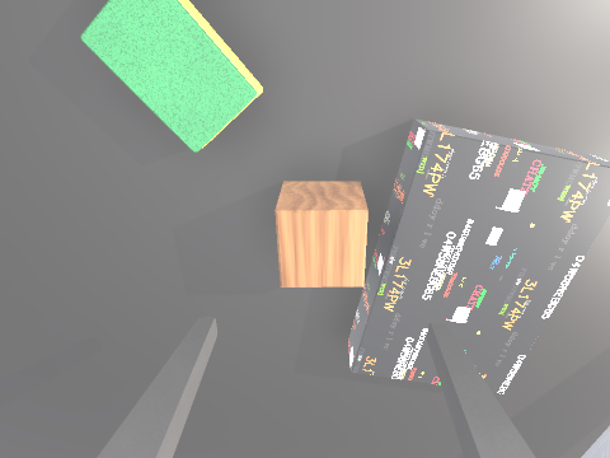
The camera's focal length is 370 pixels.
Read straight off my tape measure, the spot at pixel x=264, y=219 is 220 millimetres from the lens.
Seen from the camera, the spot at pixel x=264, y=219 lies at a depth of 220 millimetres.
